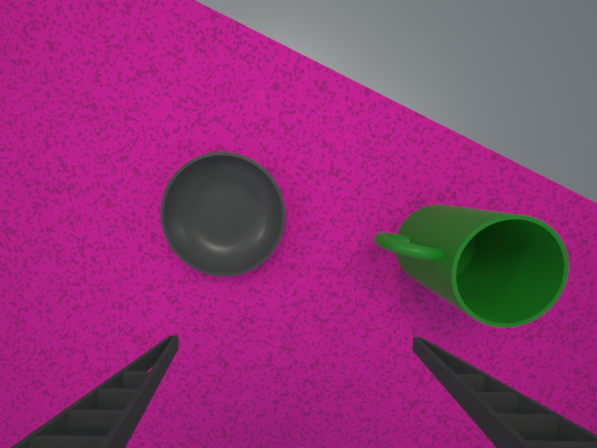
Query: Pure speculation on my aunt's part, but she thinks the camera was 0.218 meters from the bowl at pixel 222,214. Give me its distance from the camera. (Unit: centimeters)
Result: 29.7 cm.
